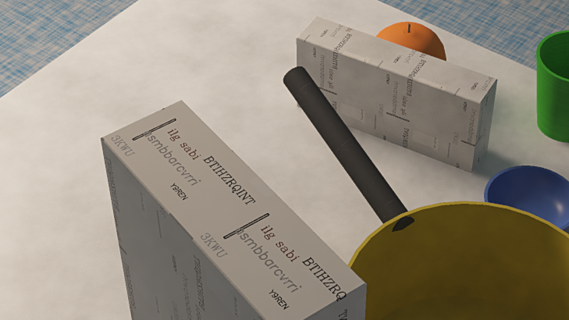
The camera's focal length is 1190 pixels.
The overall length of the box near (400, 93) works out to 19.5cm.
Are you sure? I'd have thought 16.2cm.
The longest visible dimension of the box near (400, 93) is 19.5cm.
